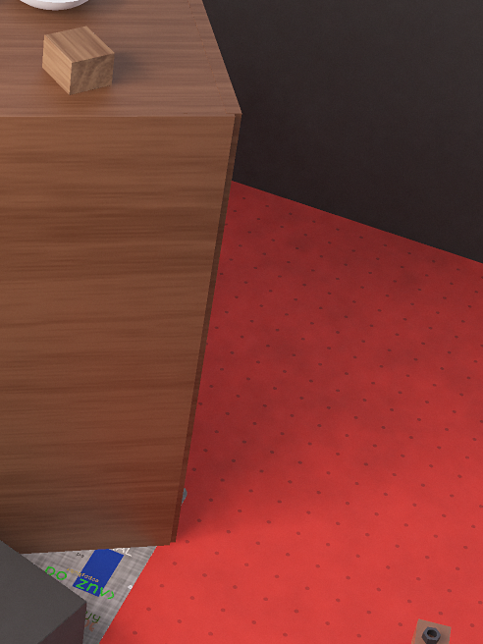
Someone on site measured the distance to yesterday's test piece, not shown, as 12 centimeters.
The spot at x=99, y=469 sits 152 centimeters from the camera.
